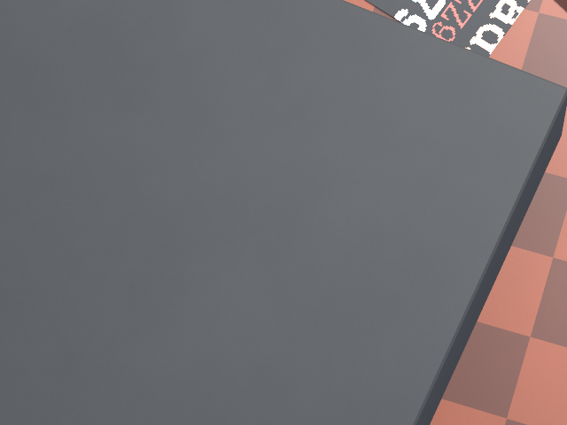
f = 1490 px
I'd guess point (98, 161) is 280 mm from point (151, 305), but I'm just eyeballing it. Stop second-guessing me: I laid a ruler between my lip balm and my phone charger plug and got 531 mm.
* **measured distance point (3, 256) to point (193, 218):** 63 mm
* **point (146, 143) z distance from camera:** 490 mm
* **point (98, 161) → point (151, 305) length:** 53 mm
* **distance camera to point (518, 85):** 481 mm
